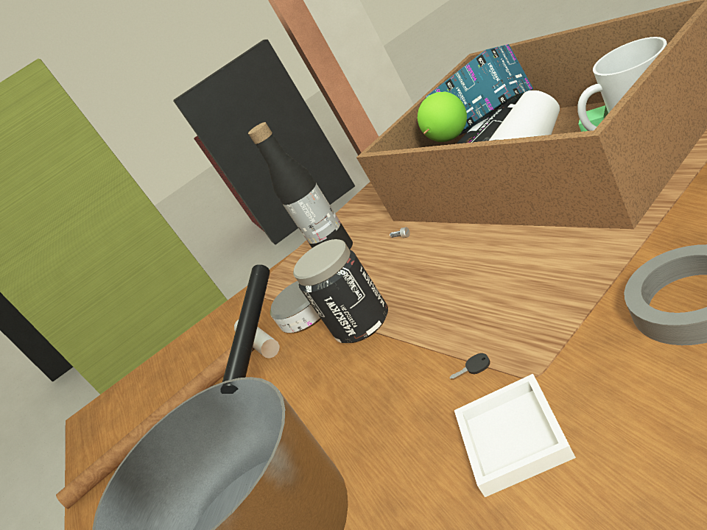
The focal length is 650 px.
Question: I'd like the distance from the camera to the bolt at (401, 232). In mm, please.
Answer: 950

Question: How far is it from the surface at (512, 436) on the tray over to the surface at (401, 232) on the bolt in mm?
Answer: 436

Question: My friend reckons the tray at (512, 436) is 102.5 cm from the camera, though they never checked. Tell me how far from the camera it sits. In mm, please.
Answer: 565

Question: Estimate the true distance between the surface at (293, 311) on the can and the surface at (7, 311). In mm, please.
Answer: 2693

